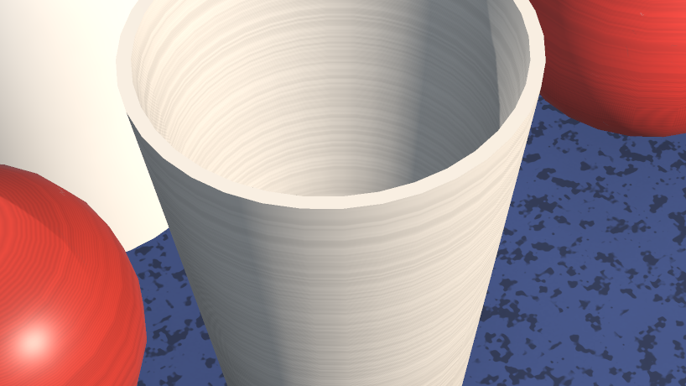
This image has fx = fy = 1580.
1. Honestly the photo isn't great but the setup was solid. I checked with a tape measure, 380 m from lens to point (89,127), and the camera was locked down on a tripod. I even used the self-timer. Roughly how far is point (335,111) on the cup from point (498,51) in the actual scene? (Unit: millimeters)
It comes to 54 millimeters.
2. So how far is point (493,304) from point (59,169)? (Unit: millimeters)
Roughly 114 millimeters in a straight line.
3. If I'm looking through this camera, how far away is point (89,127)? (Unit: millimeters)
That 380 m doesn't fit this picture. I'd estimate 382 millimeters.
